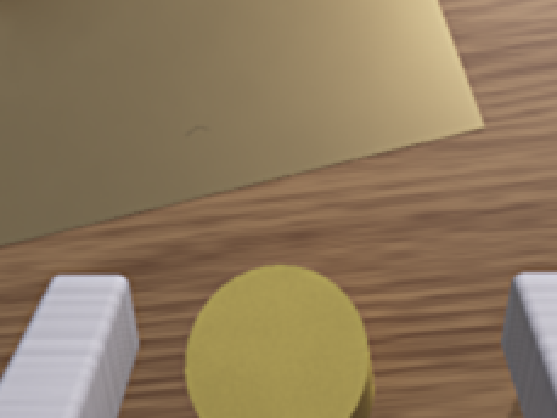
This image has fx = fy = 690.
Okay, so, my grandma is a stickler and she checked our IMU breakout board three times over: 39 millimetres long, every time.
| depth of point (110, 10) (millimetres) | 285 |
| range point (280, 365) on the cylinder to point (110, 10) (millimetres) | 189 |
